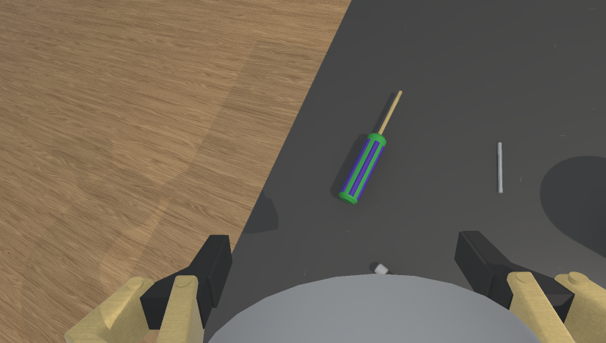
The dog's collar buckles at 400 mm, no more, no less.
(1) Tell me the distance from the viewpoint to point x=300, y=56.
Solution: roughly 1569 mm
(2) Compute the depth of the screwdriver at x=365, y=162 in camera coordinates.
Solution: roughly 332 mm
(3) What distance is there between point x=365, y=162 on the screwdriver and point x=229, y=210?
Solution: roughly 1112 mm
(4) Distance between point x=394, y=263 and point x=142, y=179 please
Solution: roughly 1503 mm
